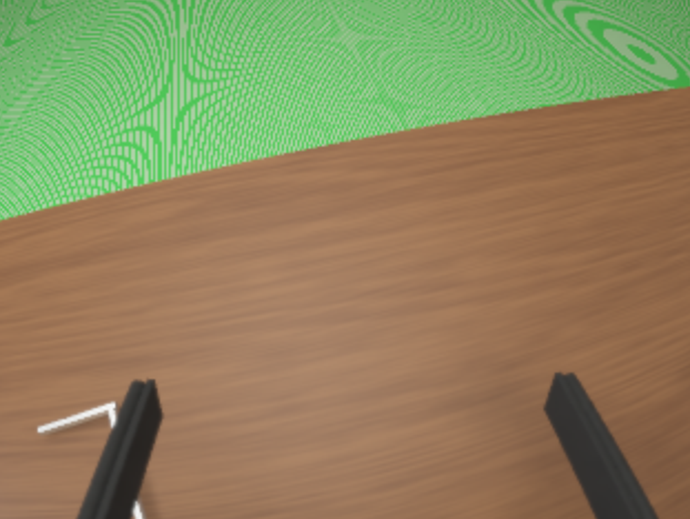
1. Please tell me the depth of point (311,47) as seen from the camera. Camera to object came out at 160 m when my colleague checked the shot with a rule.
About 163.7 cm, going by the photo. Is 160 m a typo?
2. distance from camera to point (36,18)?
Around 196.2 cm.
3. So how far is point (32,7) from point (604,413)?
Around 279.6 cm.
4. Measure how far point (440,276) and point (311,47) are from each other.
Around 162.3 cm.
